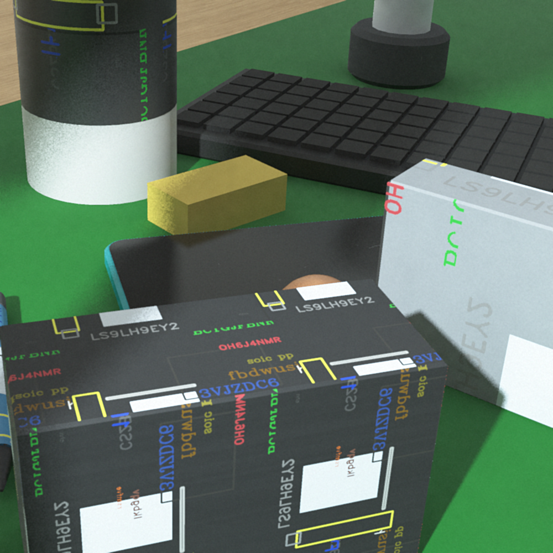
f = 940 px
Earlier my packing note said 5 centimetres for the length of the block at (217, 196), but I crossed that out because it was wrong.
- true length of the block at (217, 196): 7 centimetres
